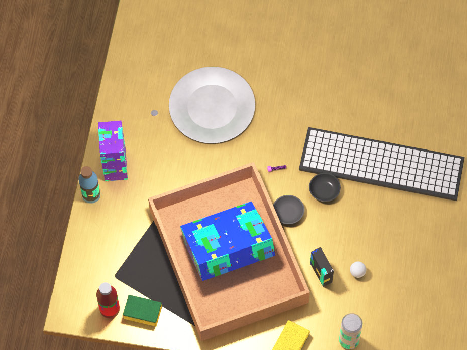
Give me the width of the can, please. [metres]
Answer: About 0.05 m across.
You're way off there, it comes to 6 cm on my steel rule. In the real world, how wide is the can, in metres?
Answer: 0.06 m wide.
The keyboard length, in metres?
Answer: It's 0.5 m long.
